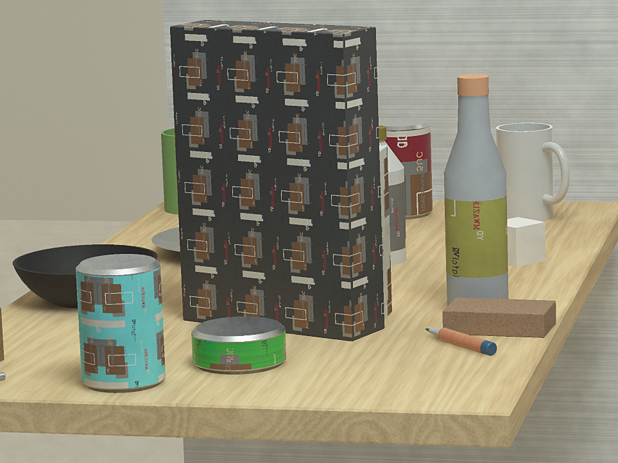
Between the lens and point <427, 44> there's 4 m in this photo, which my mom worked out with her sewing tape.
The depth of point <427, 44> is 4 m.
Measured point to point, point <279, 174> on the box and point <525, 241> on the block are 0.52 m apart.
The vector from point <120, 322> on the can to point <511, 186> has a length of 1.08 m.
